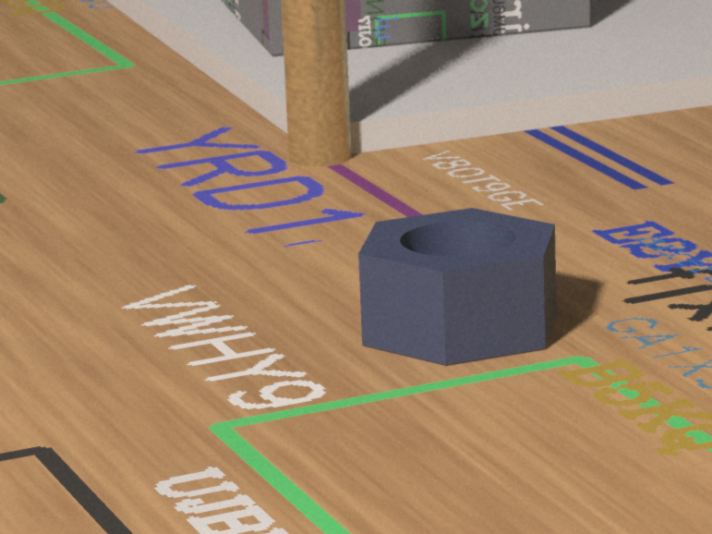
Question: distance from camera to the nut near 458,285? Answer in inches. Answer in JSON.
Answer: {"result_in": 20.2}

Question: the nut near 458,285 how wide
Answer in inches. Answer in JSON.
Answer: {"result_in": 1.3}

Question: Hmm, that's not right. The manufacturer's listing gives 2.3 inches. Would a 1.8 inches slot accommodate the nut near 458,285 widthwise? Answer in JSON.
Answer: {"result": false}

